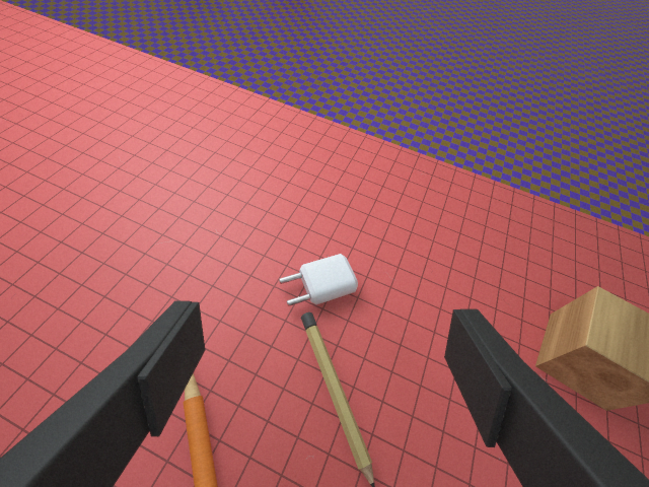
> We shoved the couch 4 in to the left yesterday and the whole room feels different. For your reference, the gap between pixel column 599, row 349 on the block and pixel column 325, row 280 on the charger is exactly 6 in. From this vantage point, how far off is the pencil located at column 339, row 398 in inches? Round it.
approx. 7 in
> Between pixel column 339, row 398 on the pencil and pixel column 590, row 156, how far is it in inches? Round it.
approx. 62 in
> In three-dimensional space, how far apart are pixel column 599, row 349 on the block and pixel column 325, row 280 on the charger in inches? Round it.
6 in
